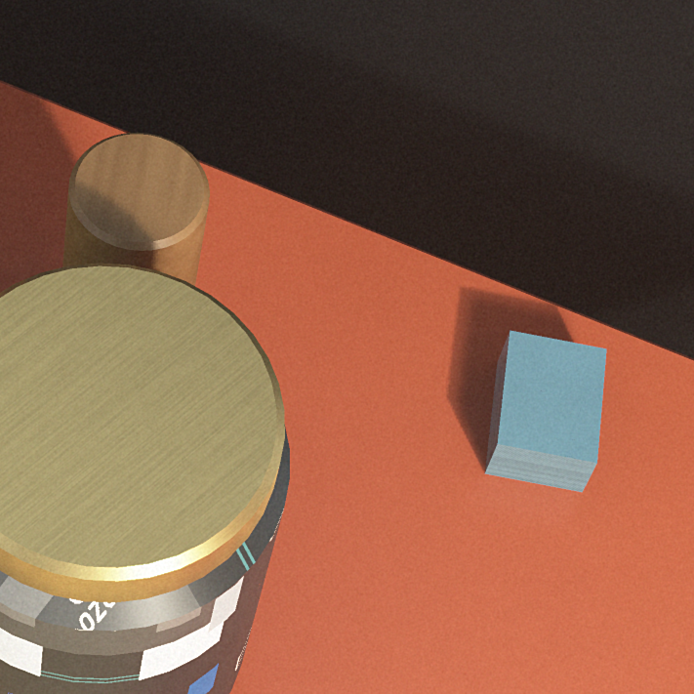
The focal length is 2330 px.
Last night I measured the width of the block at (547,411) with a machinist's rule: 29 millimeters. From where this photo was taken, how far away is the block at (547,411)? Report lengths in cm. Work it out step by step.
Real span ≈ 2.9 cm (your figure)
Endpoints: (493, 405), (601, 417)
Apparent span = √((601 - 493)² + (417 - 405)²) = 109 px
Depth = focal length × real span / apparent span = 2330 × 2.9 / 109 = 62.0 cm
